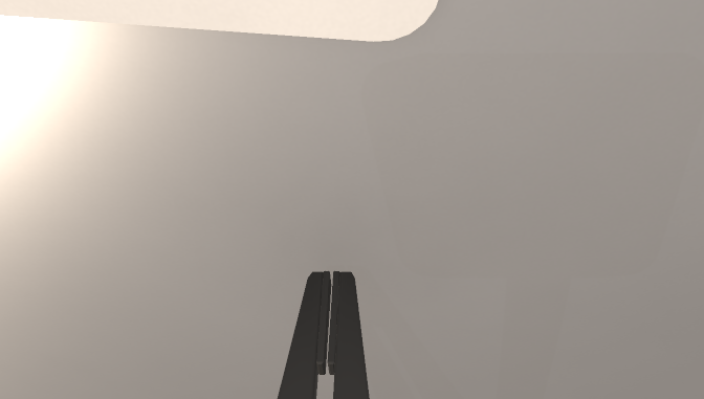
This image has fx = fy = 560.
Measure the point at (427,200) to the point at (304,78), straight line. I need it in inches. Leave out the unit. 1.4
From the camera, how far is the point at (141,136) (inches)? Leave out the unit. 4
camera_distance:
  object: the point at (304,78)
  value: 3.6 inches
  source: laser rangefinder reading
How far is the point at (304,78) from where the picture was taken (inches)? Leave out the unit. 3.6
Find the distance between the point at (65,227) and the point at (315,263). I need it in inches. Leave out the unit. 2.1
